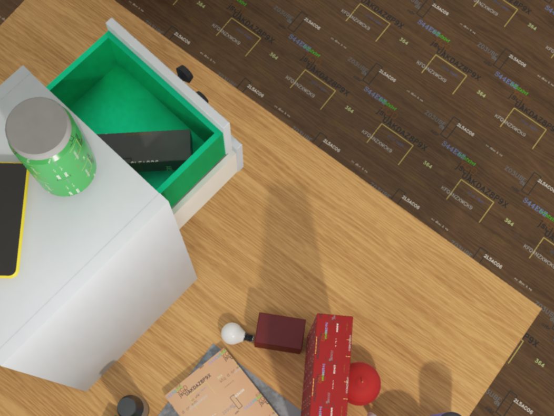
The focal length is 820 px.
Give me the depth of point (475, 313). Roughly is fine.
Around 151 cm.
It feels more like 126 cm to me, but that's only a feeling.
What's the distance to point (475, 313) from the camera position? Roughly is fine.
Around 151 cm.
